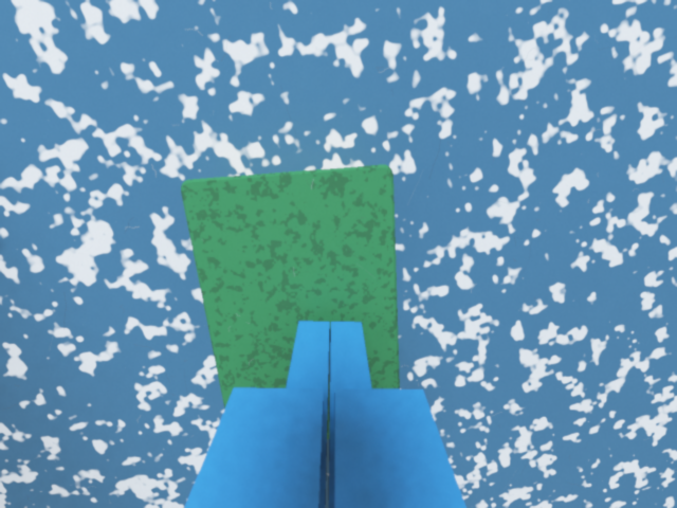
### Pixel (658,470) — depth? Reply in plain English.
Close to 6.8 inches.

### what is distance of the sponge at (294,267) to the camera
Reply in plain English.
It's 4.1 inches away.

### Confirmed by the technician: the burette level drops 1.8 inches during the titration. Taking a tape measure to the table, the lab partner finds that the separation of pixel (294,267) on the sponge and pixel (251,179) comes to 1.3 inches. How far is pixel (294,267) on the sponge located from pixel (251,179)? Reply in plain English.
1.3 inches

